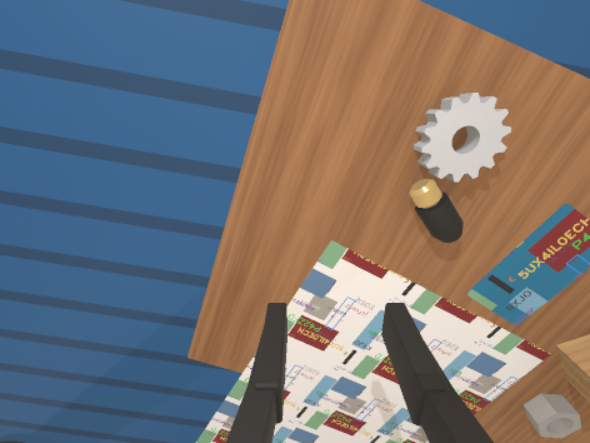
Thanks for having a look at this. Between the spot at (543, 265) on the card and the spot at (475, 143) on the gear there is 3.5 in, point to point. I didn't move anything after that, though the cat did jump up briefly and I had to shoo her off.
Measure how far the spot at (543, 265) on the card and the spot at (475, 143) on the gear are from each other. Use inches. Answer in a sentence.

It comes to 3.5 in.

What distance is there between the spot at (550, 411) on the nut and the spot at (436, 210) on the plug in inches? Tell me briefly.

Straight line: 7 in.

